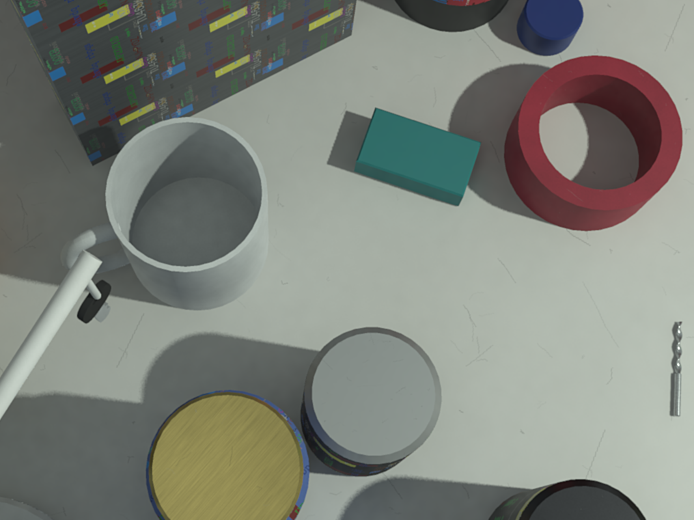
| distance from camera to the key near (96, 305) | 53 cm |
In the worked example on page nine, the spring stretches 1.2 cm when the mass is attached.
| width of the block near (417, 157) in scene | 4.3 cm |
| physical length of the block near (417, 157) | 7.1 cm |
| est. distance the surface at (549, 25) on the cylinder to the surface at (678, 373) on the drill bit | 23.8 cm |
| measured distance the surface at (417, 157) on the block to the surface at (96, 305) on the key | 29.8 cm |
